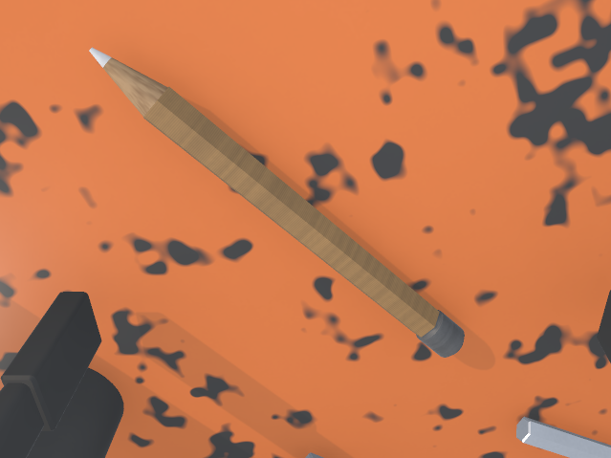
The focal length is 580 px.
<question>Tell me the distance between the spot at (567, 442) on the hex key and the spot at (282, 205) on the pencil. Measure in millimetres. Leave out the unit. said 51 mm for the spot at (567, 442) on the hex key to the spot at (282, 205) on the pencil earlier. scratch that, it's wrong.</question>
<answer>88</answer>
